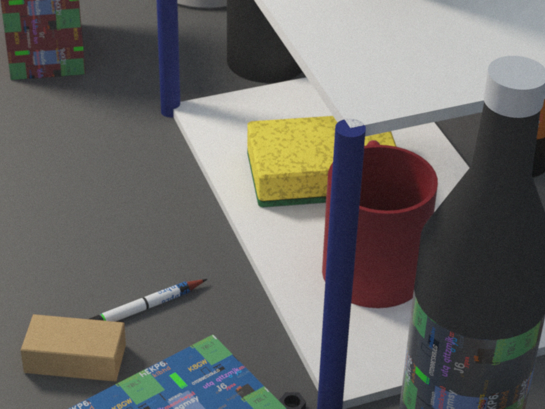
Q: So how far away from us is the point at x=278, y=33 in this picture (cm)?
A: 81.5 centimetres.
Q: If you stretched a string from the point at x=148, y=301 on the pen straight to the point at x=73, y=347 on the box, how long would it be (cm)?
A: 7.8 centimetres.
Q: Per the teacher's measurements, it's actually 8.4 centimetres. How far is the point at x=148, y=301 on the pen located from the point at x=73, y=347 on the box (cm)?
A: 8.4 centimetres.
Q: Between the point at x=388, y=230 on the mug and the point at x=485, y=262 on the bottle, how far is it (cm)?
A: 21.8 centimetres.
